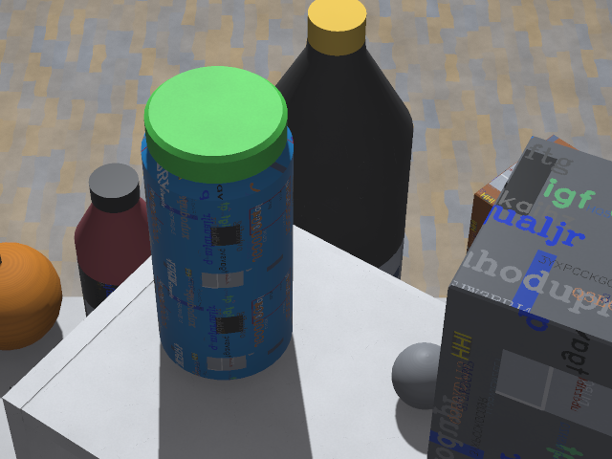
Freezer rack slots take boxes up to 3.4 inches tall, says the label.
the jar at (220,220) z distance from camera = 22.6 inches
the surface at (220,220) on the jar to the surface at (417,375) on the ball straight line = 4.7 inches
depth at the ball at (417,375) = 24.7 inches
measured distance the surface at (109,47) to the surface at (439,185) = 21.8 inches
